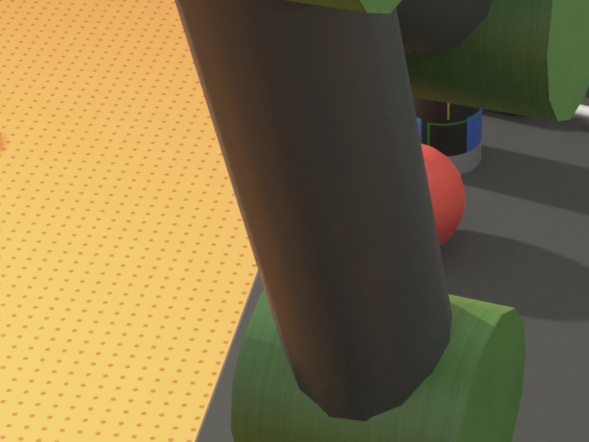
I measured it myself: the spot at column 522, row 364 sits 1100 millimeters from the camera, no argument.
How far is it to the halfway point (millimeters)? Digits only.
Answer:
550
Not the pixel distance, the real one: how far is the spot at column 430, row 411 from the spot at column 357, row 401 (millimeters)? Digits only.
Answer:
41
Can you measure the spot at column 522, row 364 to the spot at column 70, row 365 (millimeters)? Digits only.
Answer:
2071
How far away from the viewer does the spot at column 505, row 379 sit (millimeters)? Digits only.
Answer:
1067
